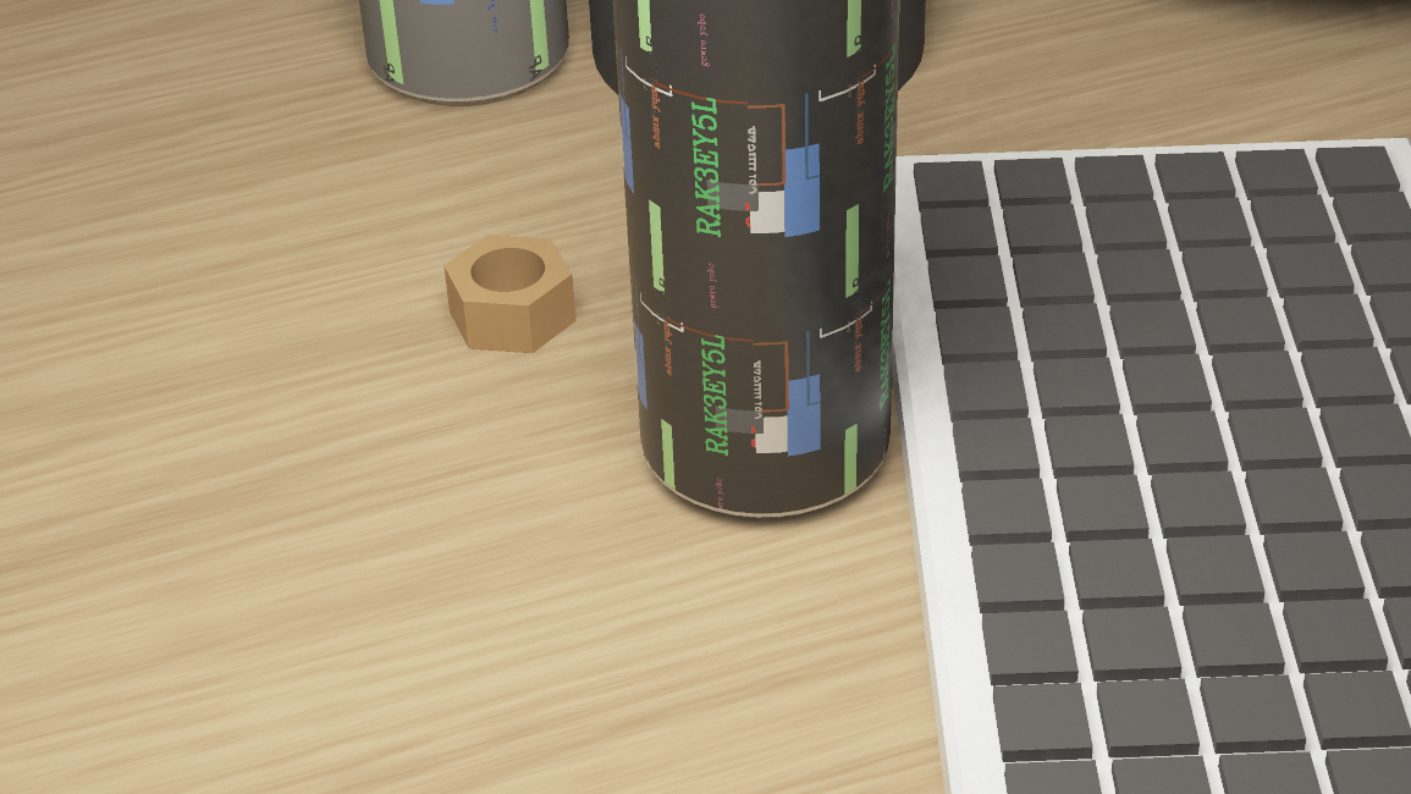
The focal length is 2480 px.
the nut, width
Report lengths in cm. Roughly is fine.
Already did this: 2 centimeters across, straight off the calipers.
2 centimeters
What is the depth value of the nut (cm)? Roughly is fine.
40 centimeters
